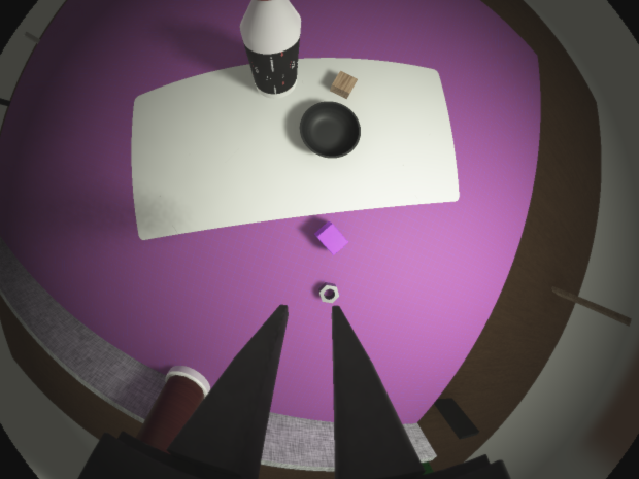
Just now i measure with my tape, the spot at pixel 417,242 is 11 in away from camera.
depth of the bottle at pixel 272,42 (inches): 5
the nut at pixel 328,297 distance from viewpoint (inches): 10.7
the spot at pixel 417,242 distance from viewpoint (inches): 11
